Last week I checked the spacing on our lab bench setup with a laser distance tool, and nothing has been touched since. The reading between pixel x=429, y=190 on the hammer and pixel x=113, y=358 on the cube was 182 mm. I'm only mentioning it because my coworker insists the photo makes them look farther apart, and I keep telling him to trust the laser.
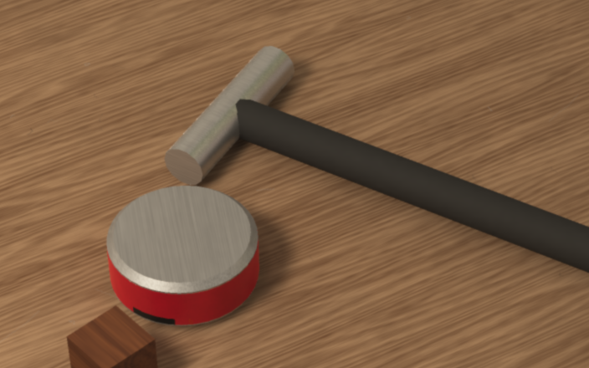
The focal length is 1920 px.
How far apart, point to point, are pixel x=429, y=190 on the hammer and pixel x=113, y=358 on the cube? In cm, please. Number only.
18.2
